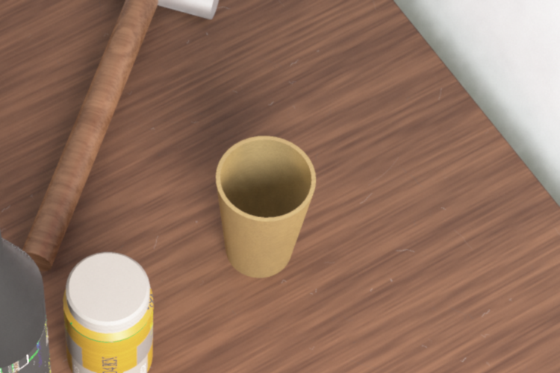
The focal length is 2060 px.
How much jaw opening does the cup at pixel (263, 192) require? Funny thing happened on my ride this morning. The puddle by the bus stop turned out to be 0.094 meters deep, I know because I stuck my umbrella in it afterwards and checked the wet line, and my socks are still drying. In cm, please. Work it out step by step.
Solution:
Depth: about 144.0 cm
Endpoints: (220, 212), (310, 200)
Apparent size = sqrt((310 - 220)^2 + (212 - 200)^2) = 91 px
Physical size = depth * apparent size / focal length = 144.0 * 91 / 2060 = 6.4 cm
